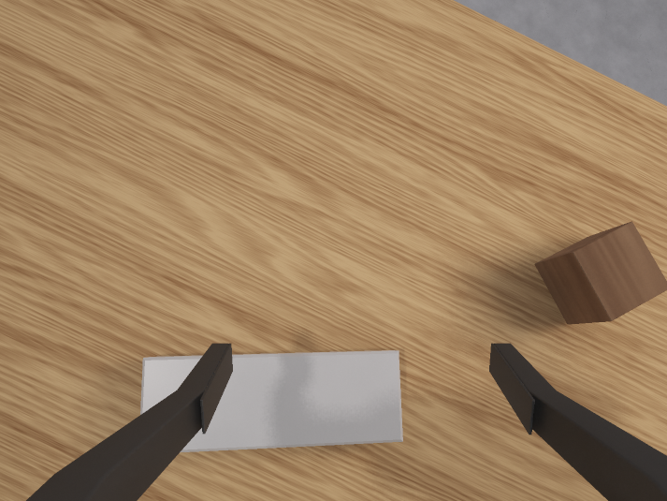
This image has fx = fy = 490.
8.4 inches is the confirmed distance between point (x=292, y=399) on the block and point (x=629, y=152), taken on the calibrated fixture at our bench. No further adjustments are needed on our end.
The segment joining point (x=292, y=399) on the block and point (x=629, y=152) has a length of 8.4 inches.
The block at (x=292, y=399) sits 7.8 inches from the camera.
